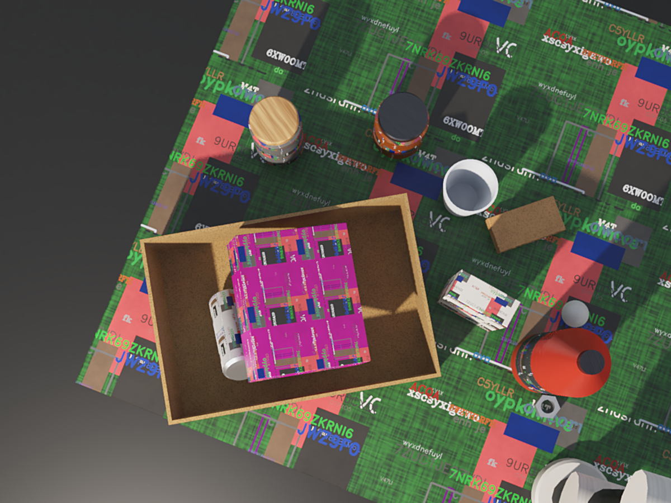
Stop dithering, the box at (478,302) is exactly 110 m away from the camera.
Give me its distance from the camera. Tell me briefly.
I think there's been a mix-up: it looks like 1.37 m, not 110 m.

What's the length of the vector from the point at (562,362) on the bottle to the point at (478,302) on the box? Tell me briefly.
~0.16 m

